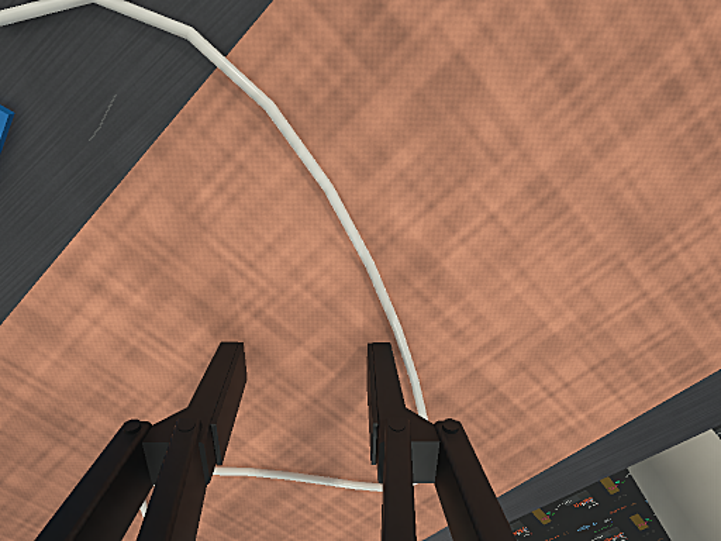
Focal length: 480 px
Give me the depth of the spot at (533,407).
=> Along the camera's viewing axis, the spot at (533,407) is 0.198 m out.
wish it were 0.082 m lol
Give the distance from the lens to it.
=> Measured from the camera, the spot at (533,407) is 0.198 m away.
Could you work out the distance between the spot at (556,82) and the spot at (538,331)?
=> Straight-line distance, the spot at (556,82) to the spot at (538,331): 0.088 m.
